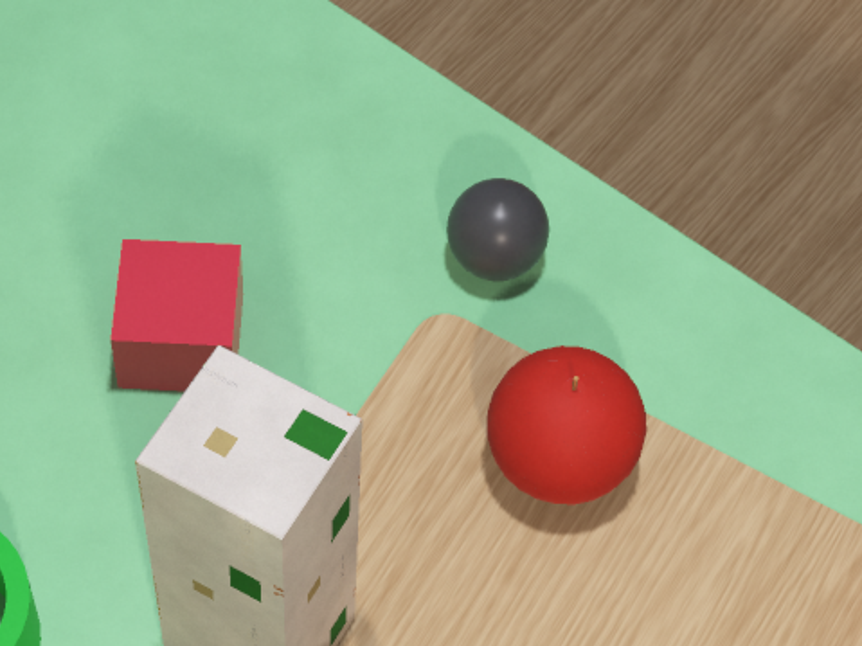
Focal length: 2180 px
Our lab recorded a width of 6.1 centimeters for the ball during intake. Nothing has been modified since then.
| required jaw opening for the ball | 6.1 centimeters. |
